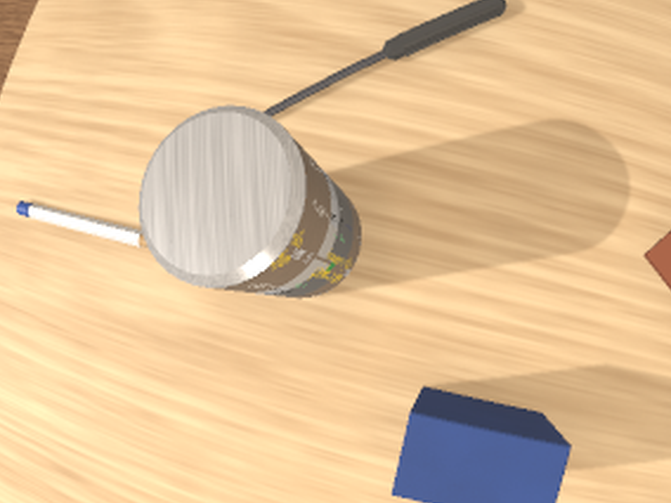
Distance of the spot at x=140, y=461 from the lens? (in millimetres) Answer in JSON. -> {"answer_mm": 321}
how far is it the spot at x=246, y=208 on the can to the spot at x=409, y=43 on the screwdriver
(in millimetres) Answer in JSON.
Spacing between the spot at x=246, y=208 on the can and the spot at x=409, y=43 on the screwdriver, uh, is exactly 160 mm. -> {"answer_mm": 160}
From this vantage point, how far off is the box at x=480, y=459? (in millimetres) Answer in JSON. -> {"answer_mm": 196}
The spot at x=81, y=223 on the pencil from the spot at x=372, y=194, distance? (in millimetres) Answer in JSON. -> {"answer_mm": 180}
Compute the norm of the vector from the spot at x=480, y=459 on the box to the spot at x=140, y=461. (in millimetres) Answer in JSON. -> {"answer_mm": 214}
